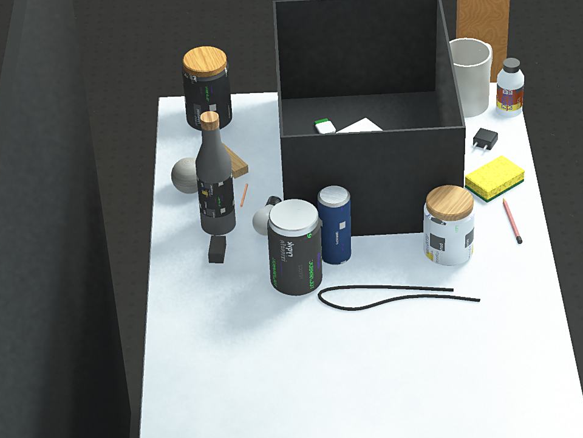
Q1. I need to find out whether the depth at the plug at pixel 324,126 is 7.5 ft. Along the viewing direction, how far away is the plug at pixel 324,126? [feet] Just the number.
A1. 10.2

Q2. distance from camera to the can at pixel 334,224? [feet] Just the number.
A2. 9.1

